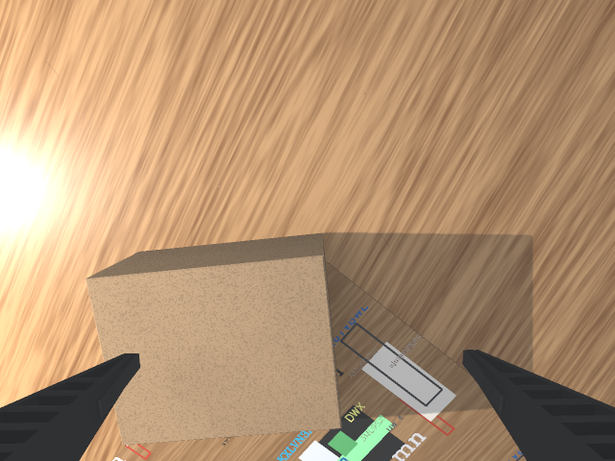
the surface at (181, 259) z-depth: 0.213 metres.
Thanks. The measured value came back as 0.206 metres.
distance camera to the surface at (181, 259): 0.206 metres.
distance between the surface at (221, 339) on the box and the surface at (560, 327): 0.219 metres.
